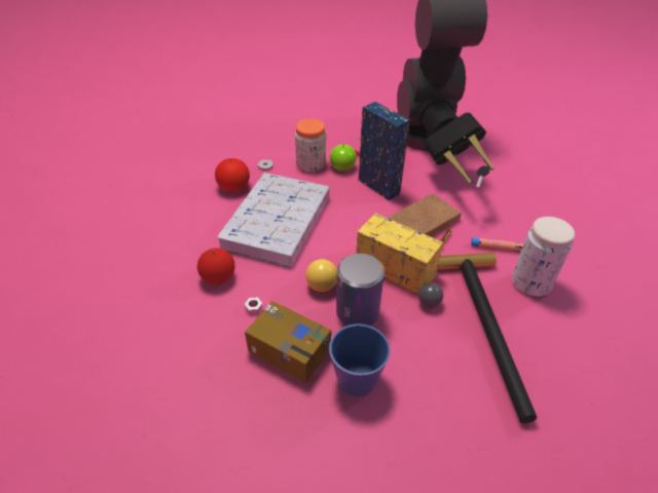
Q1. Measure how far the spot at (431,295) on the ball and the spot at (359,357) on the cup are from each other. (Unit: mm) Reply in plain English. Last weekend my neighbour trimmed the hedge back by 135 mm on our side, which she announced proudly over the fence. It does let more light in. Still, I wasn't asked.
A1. 165 mm

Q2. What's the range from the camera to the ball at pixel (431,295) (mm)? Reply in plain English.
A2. Maybe 847 mm.

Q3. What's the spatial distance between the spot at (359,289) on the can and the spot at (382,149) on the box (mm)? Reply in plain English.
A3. Straight line: 368 mm.

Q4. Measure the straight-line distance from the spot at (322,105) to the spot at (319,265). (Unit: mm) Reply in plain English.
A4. It's about 662 mm.

